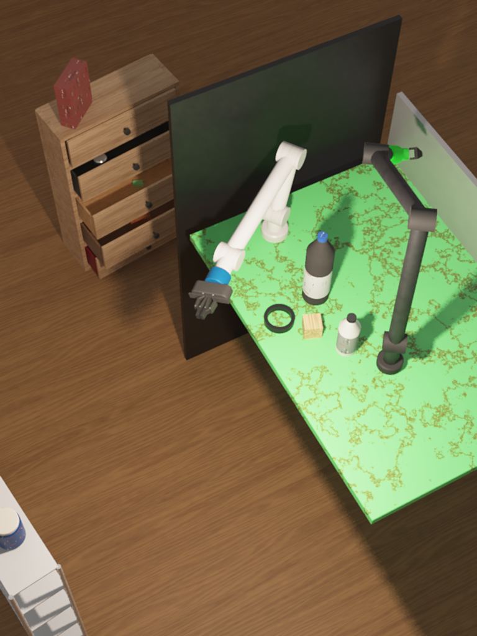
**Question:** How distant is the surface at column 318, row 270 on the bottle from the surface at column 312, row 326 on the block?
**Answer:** 0.18 metres

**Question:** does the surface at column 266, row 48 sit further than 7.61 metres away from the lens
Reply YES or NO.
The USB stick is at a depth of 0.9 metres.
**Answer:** NO

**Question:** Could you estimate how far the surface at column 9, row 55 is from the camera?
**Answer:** 5.29 metres

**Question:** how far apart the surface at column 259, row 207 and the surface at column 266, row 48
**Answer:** 2.34 metres

